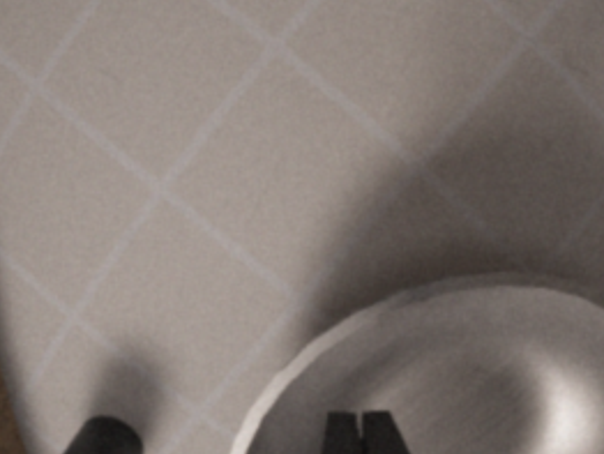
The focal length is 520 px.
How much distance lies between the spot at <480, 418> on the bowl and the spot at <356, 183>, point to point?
Just about 7.9 cm.

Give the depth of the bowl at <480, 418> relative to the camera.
The camera is 14 cm from the bowl at <480, 418>.

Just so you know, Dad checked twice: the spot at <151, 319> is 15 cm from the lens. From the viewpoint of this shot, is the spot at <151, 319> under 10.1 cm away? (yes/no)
no

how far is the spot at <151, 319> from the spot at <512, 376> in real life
It comes to 11.3 cm.

